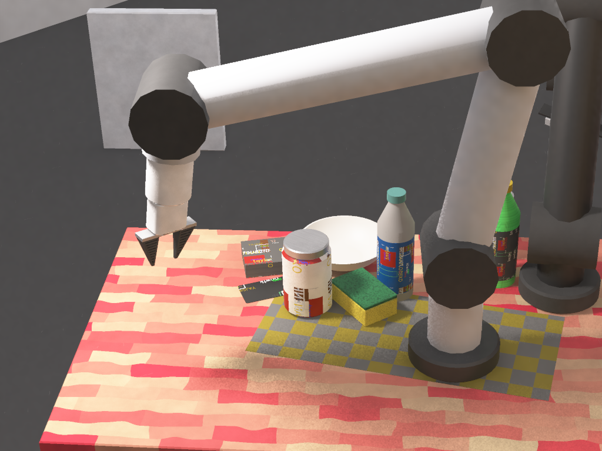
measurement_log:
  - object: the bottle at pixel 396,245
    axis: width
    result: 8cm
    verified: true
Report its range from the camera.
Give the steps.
Actual span = 8.0 cm (from the question)
Endpoints: (376, 244), (413, 244)
Apparent span = 413 - 376 = 37 px
Focal length: about 1200 px
Depth = focal length * actual span / apparent span = 1200 * 8.0 / 37 = 259.5 cm
